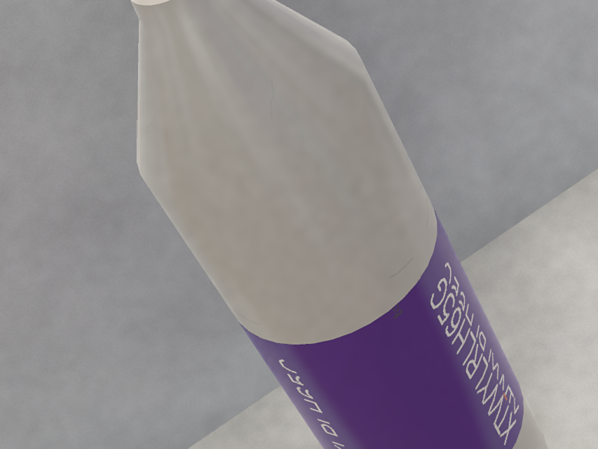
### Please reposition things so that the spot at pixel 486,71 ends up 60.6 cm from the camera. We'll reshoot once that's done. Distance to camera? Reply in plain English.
68.3 cm or so.

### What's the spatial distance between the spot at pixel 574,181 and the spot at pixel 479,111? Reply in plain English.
Roughly 8.3 cm.

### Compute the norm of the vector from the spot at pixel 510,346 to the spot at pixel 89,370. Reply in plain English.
Looks like 20.2 cm.

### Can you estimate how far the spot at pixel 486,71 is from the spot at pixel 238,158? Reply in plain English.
24.7 cm or so.

